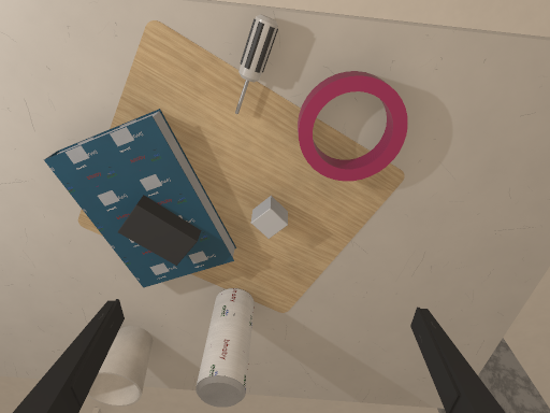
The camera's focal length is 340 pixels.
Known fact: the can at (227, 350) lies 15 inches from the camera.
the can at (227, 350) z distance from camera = 15 inches.
